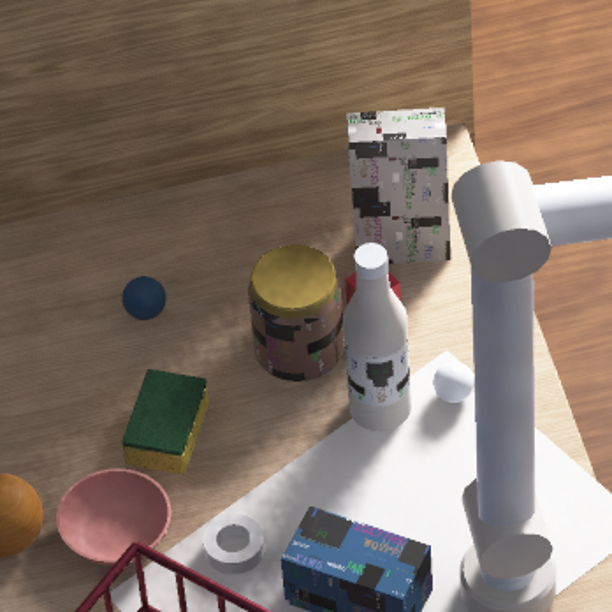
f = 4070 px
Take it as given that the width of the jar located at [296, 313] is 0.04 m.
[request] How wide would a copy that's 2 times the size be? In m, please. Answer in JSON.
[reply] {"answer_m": 0.08}
